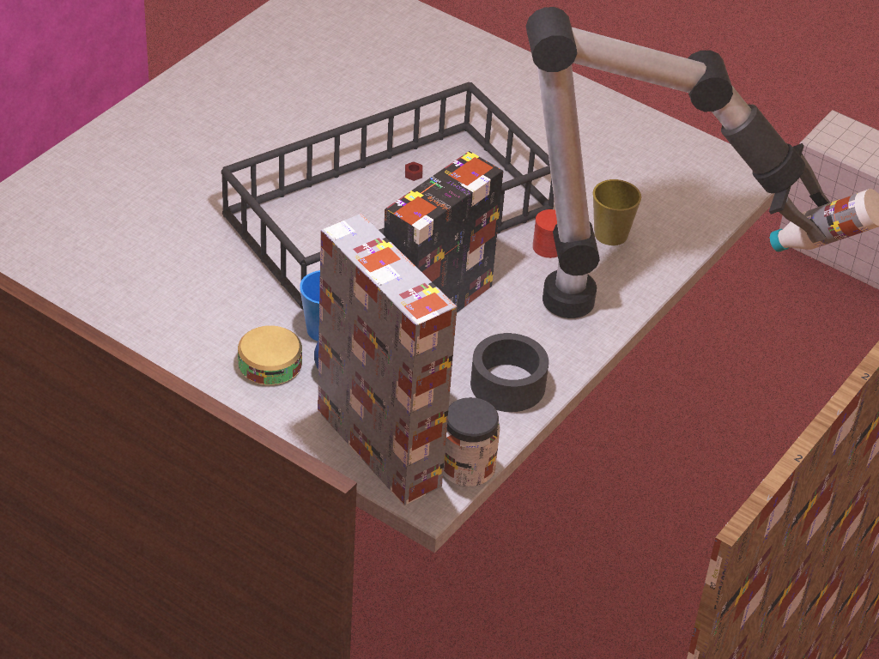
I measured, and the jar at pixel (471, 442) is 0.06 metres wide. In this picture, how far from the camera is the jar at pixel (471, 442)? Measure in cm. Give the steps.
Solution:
Real span = 6.0 cm (your figure)
Opposite edges: (446, 439), (498, 444)
Span in the image = √((498 - 446)² + (444 - 439)²) = 52 px
Focal length ≈ 1940 px
Depth = focal length · real span / span in the image = 1940 · 6.0 / 52 = 223.8 cm
